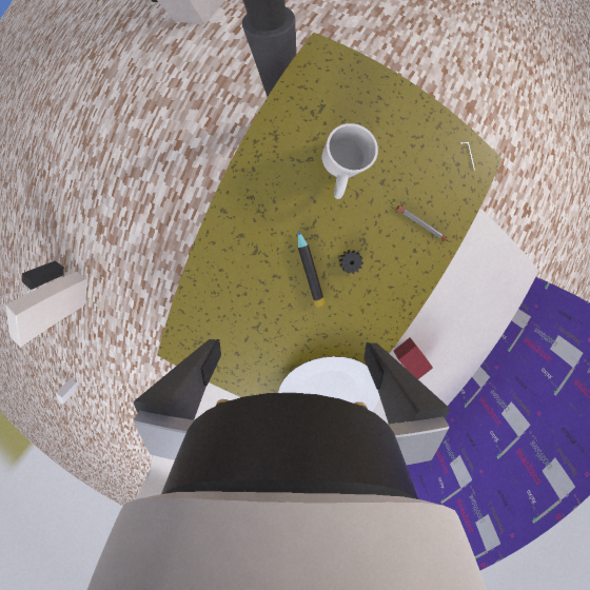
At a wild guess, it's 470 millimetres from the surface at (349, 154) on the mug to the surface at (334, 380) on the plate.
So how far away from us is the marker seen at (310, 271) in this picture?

407 millimetres.

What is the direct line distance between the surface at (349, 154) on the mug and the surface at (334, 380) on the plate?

About 412 millimetres, straight-line.

